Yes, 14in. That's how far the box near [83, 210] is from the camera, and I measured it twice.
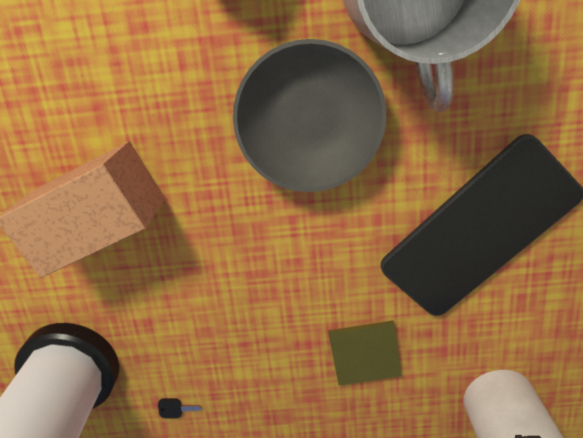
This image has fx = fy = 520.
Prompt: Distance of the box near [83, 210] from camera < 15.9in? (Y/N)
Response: Y.

